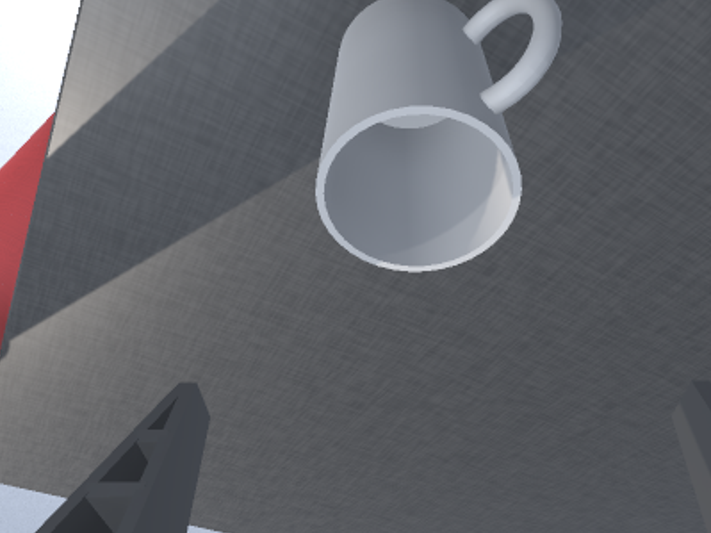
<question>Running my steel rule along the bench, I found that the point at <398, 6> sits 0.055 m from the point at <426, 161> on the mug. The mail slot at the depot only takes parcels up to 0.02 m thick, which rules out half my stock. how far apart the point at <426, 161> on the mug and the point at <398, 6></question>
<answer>0.055 m</answer>
